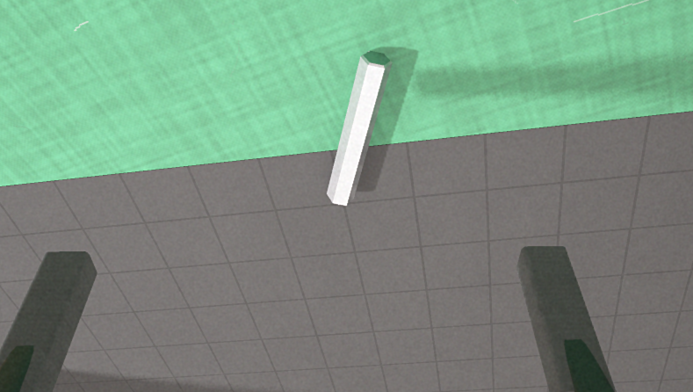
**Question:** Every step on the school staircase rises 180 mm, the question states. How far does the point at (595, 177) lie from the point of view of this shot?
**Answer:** The distance from the camera to the point at (595, 177) is 203 mm.

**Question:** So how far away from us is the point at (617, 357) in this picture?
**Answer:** The z-distance from the camera to the point at (617, 357) is 267 mm.

